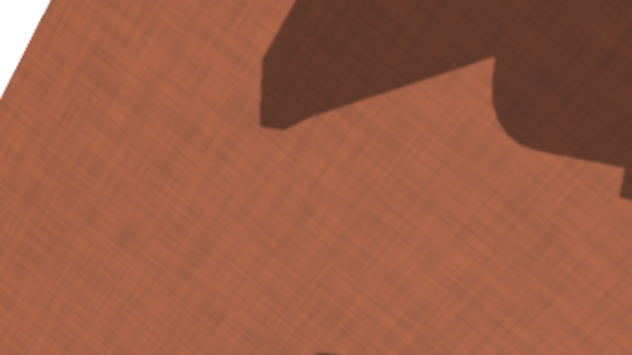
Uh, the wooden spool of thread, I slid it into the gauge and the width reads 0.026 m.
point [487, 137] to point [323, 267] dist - 0.045 m.
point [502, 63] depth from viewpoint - 0.163 m.
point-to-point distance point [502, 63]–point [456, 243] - 0.038 m.
